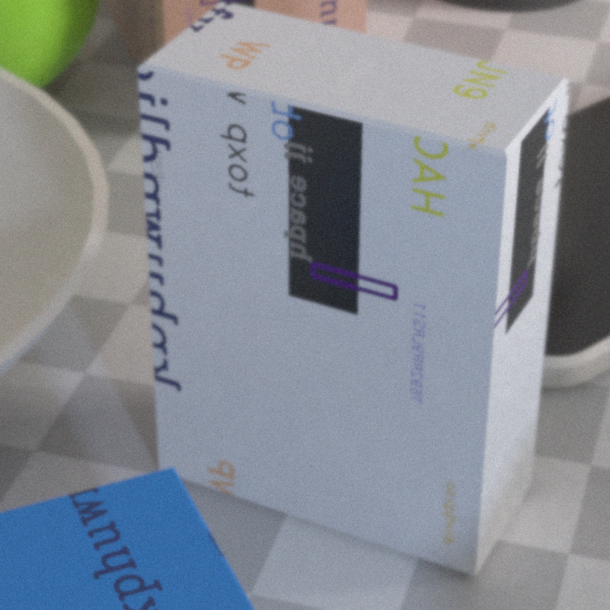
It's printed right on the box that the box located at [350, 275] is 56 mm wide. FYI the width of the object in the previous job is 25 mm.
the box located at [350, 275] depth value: 240 mm
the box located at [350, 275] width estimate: 56 mm
